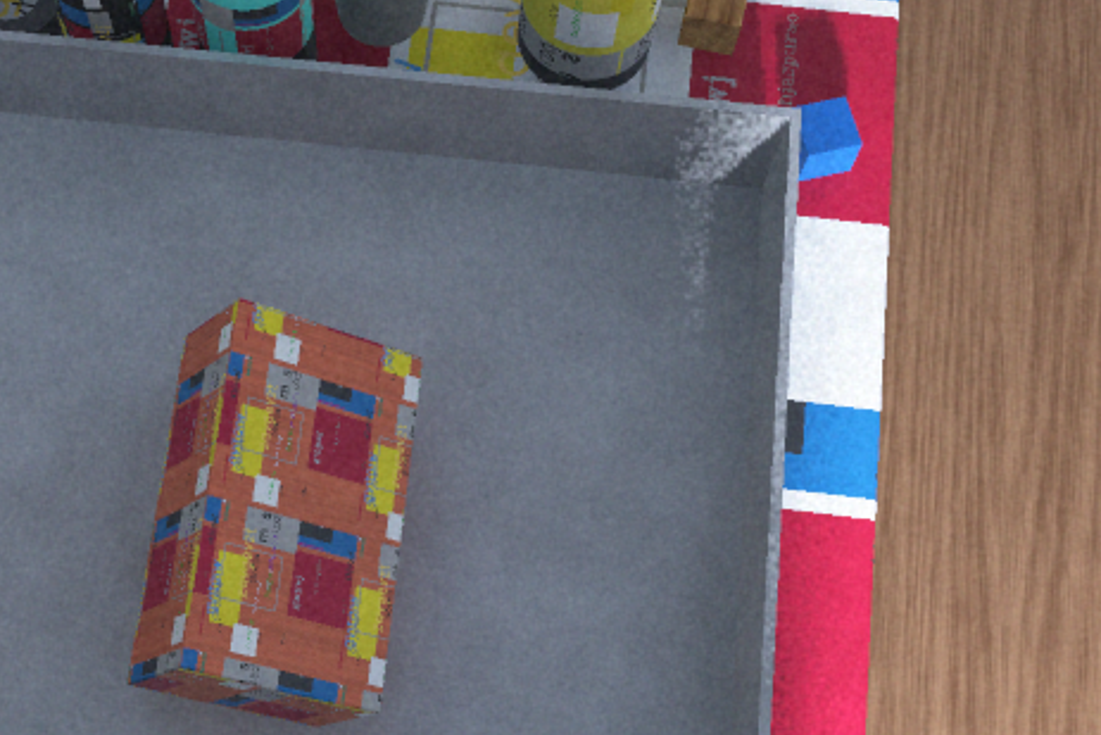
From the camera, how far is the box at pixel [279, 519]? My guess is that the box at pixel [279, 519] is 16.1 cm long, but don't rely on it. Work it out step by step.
Physical span ~ 17.4 cm
Endpoints: (250, 713), (315, 324)
Apparent span = sqrt((315 - 250)**2 + (713 - 324)**2) = 394 px
Focal length ~ 1830 px
Depth = focal length * physical span / apparent span = 1830 * 17.4 / 394 = 80.8 cm
